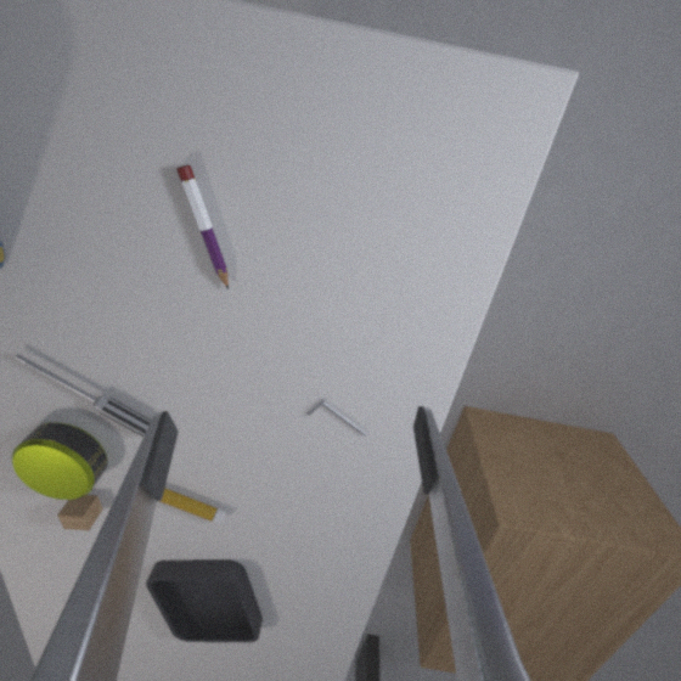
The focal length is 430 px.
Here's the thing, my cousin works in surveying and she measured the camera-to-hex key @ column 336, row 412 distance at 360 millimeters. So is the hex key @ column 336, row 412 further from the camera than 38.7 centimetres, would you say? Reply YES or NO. NO.
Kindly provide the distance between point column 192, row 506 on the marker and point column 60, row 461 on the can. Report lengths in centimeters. I get 12.2 centimetres.
